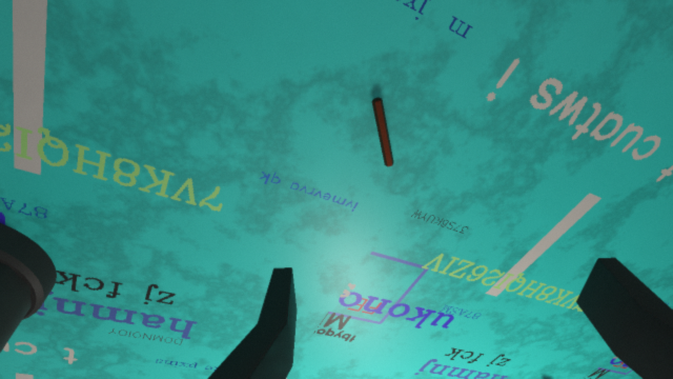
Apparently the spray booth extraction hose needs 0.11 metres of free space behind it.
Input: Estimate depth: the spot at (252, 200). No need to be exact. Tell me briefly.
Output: The depth of the spot at (252, 200) is 0.24 metres.
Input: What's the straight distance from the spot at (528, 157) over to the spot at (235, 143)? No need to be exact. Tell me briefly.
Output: The straight-line distance between the spot at (528, 157) and the spot at (235, 143) is 0.19 metres.
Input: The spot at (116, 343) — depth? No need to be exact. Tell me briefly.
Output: The depth of the spot at (116, 343) is 0.32 metres.
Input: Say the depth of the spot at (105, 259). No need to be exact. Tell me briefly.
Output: The spot at (105, 259) is at a depth of 0.26 metres.
